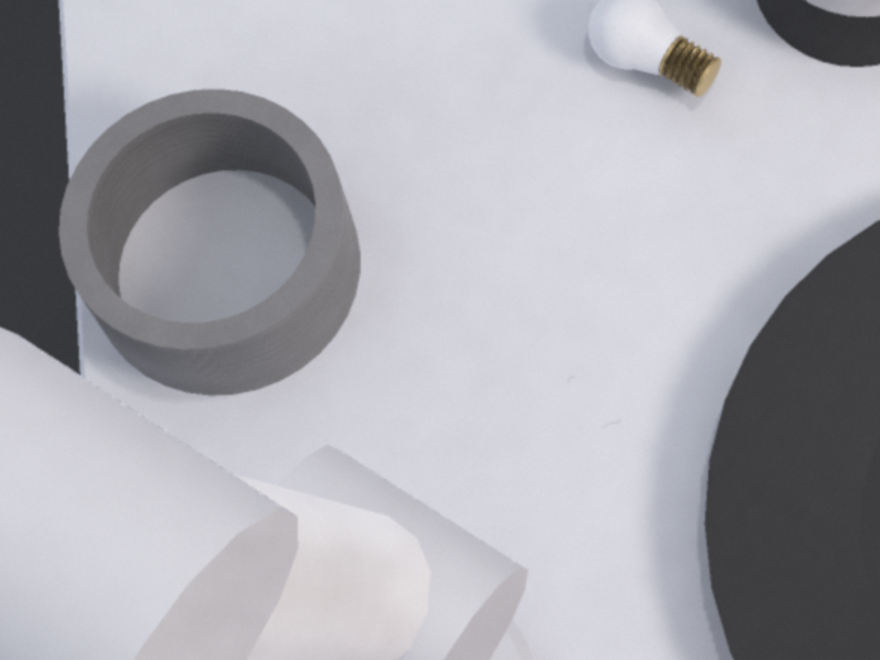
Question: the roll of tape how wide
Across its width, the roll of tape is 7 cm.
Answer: 7 cm

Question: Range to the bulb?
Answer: ~61.6 cm

